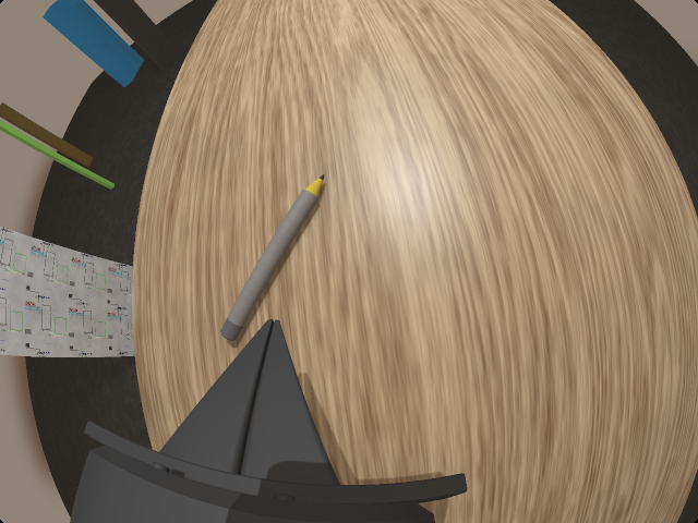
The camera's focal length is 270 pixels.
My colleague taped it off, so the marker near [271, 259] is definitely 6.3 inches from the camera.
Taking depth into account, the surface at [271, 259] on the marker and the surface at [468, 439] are 6.4 inches apart.
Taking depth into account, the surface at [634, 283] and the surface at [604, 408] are 3.5 inches apart.
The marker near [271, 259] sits 6.3 inches from the camera.
